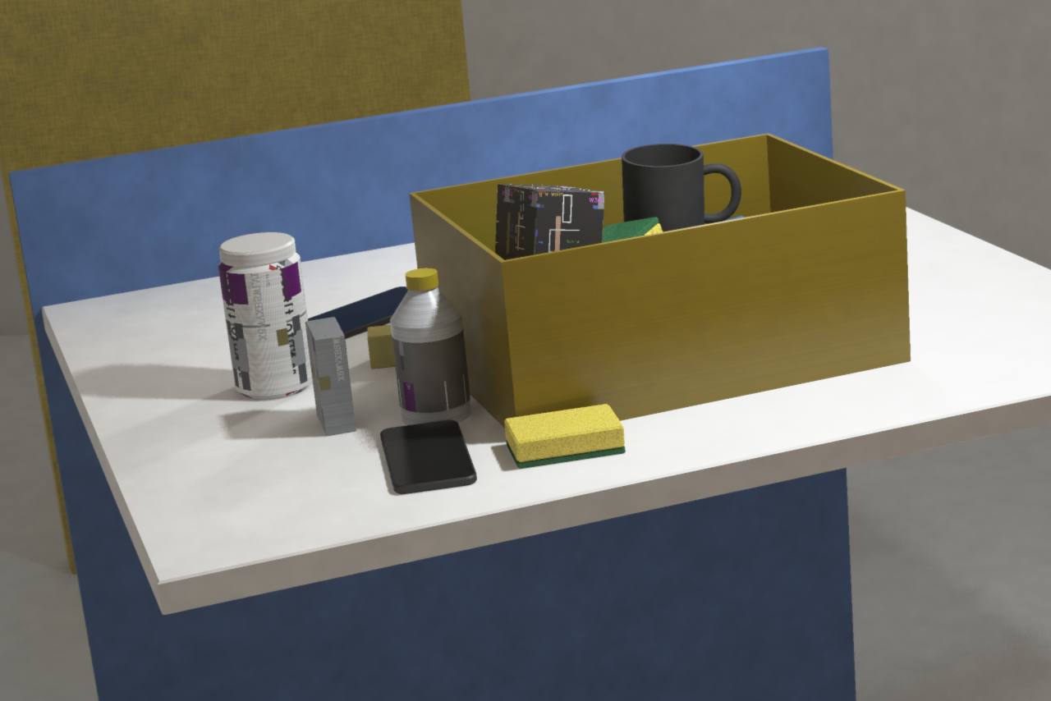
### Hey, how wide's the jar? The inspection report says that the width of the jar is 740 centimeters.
About 8 centimeters, going by the photo. Is 740 centimeters a typo?

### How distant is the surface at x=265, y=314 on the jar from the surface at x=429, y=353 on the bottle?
20 centimeters

